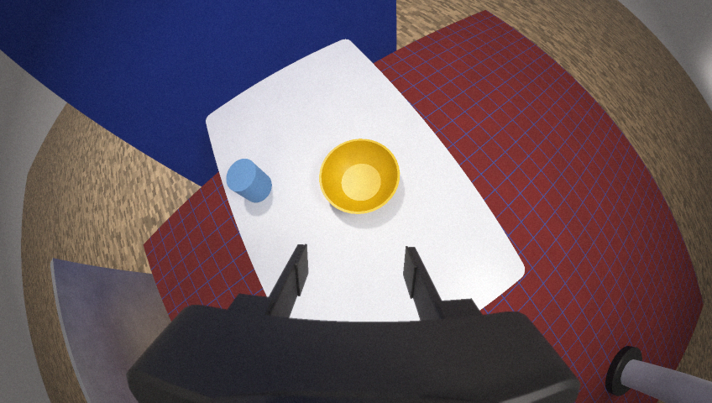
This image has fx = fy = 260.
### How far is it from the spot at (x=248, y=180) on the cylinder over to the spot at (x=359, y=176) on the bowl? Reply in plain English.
It comes to 14.9 cm.

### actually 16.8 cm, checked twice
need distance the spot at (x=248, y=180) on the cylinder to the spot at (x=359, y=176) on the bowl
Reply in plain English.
I get 16.8 cm.

